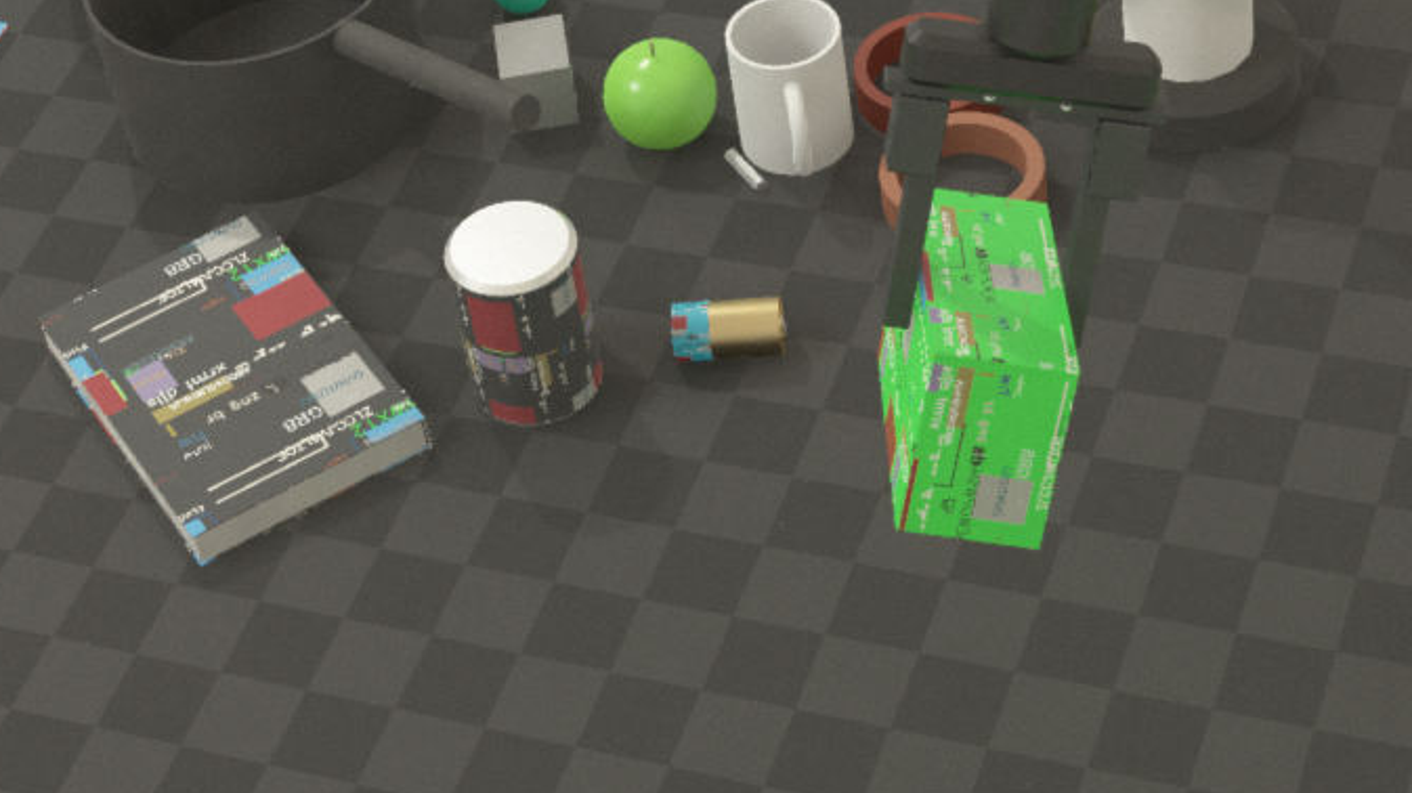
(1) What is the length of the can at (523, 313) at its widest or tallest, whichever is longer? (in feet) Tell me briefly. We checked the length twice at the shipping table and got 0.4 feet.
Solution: It's 0.4 feet long.
